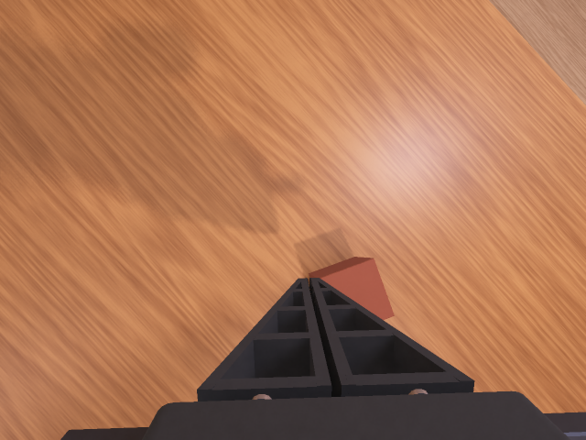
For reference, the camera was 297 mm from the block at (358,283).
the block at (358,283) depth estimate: 297 mm
